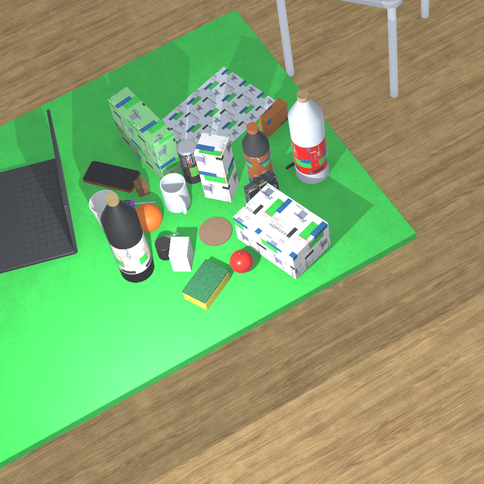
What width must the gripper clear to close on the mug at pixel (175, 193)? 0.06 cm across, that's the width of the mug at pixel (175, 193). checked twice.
About 0.06 m, going by the photo. Is 0.06 cm a typo?
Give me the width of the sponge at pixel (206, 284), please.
approximately 0.08 m
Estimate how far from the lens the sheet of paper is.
approximately 3.38 m
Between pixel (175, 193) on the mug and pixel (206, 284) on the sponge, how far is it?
approximately 0.27 m
